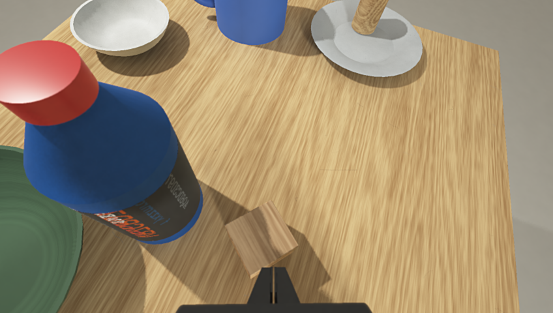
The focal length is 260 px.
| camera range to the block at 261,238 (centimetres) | 18.7 |
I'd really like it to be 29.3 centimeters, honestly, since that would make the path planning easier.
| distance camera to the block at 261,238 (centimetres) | 18.7 |
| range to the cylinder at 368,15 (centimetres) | 33 |
